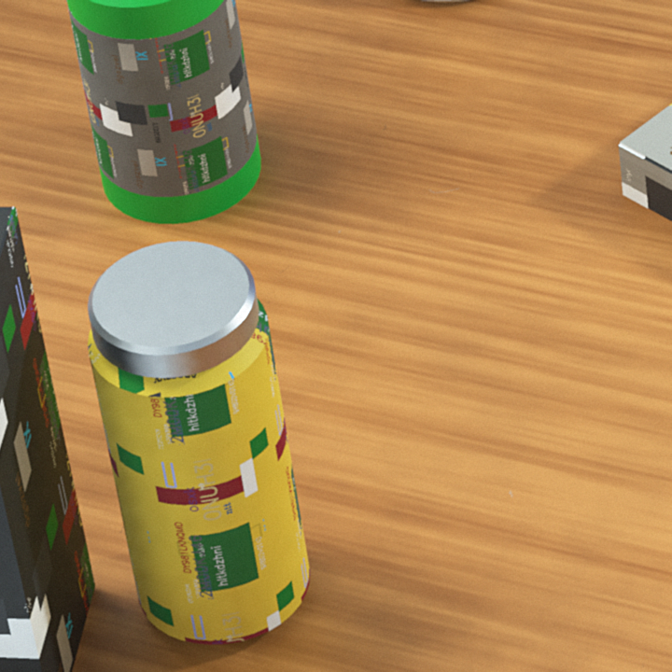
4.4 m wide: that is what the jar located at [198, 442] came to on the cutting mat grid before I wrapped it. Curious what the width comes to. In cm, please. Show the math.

4.4 m can't be right, so I'll go by the picture.
Depth ≈ 166.3 cm
Edges: (110, 457), (284, 428)
Size in the image = sqrt((284 - 110)^2 + (457 - 428)^2) = 176 px
Focal length ≈ 4570 px
Physical size = depth * size in the image / focal length = 166.3 * 176 / 4570 = 6.4 cm
